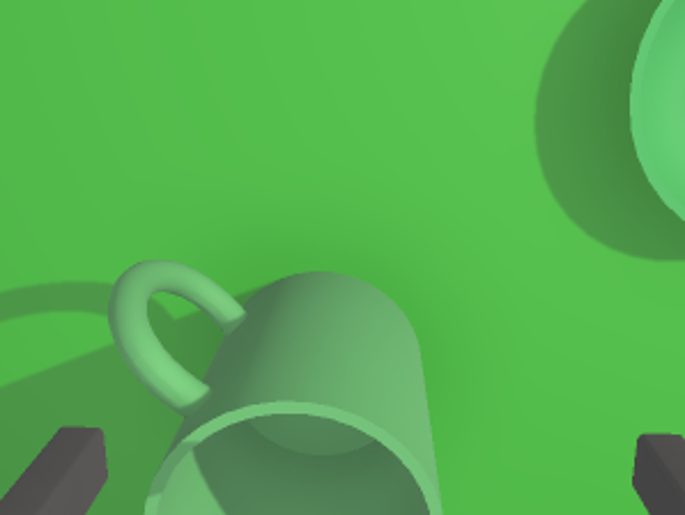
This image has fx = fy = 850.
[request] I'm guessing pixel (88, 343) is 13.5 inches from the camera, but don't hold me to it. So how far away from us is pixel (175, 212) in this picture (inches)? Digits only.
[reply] 11.7
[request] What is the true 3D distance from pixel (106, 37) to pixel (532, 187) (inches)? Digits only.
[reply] 5.8
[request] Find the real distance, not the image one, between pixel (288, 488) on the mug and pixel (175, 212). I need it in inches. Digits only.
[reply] 4
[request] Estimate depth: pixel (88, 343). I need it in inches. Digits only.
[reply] 12.2
